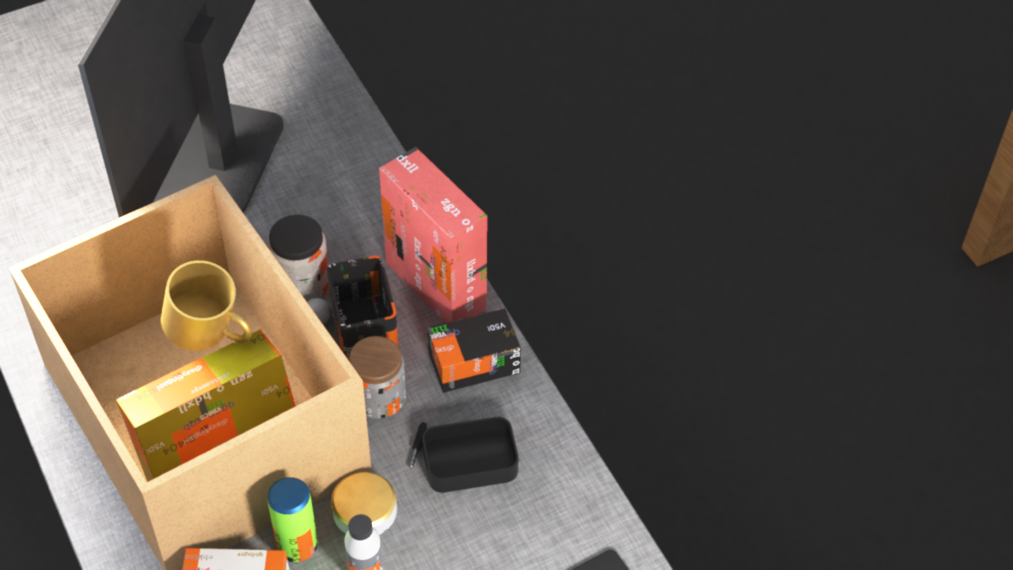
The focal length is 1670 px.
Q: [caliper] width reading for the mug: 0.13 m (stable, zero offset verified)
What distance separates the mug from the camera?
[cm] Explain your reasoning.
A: True size = 13.0 cm (given)
Edge pixels: (162, 312), (234, 298)
Size in the image = sqrt((234 - 162)**2 + (312 - 298)**2) = 73 px
Depth = focal length * true size / size in the image = 1670 * 13.0 / 73 = 297.4 cm
